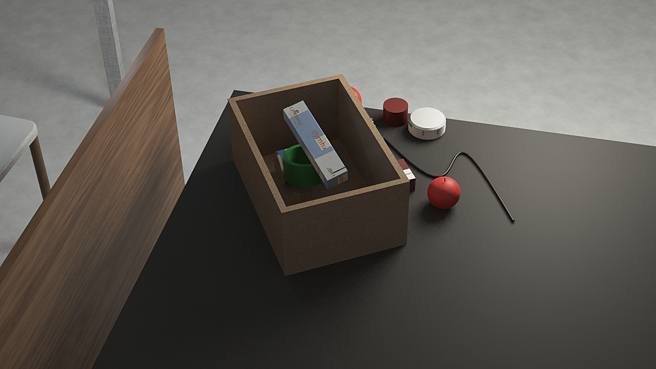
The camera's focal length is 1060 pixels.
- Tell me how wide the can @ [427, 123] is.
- about 0.08 meters
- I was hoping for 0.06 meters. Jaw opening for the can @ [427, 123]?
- about 0.08 meters
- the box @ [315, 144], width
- about 0.05 meters
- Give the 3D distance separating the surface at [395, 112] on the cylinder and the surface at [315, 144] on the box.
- about 0.35 meters
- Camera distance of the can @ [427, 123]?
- about 2.39 meters
